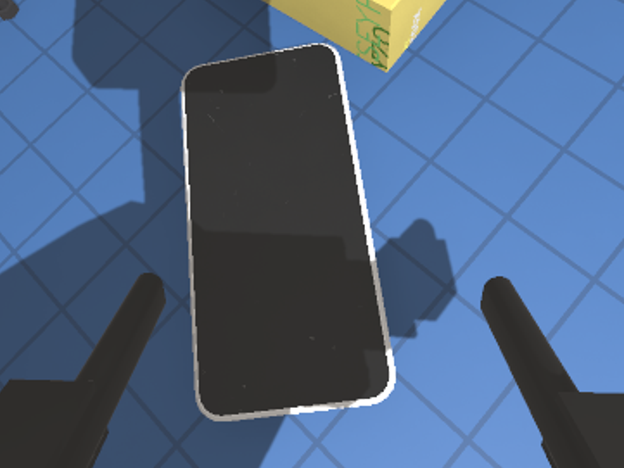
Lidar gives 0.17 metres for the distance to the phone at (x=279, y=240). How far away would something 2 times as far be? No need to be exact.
0.34 metres.
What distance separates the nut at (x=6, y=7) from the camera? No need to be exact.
About 0.22 metres.
